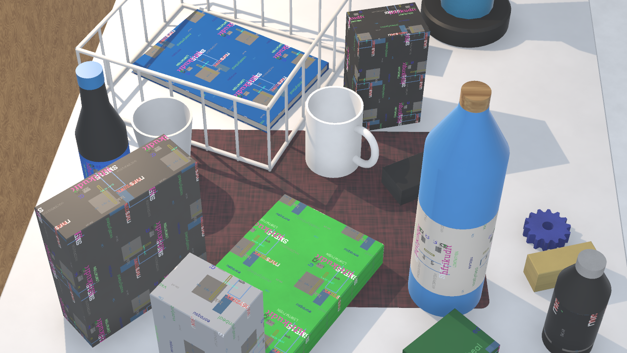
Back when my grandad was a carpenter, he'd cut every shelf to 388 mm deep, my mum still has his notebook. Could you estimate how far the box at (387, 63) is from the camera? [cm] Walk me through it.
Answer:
Actual size ≈ 11.0 cm
Edge pixels: (344, 64), (426, 67)
Size in pixels = √((426 - 344)² + (67 - 64)²) = 82 px
Focal length ≈ 1040 px
Distance from the camera = focal length · actual size / size in pixels = 1040 · 11.0 / 82 = 139.5 cm
